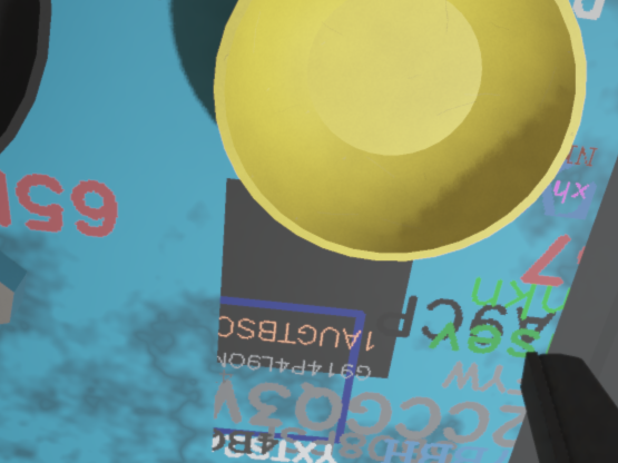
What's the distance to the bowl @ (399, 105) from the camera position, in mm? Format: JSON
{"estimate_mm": 243}

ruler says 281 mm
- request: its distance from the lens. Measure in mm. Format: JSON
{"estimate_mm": 281}

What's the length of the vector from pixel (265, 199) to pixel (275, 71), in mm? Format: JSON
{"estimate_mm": 47}

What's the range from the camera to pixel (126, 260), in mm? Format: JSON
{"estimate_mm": 329}

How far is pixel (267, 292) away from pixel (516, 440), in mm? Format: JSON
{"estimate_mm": 159}

